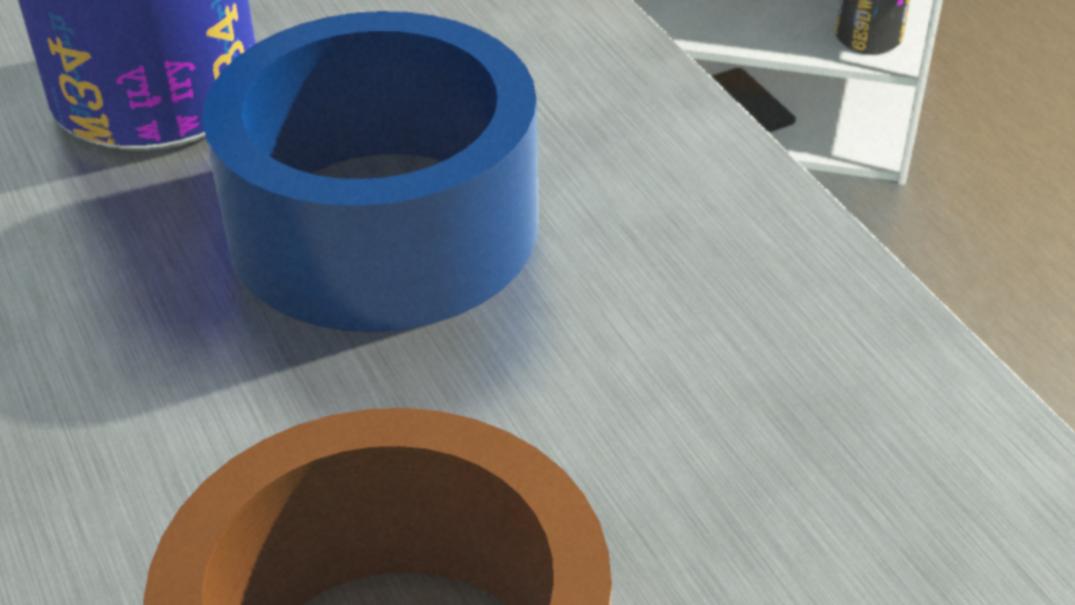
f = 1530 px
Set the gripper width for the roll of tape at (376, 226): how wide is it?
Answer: 9.4 centimetres
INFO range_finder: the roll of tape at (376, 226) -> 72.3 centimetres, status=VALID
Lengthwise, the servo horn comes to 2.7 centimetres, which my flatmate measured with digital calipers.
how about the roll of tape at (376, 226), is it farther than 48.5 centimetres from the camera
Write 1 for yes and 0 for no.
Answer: 1
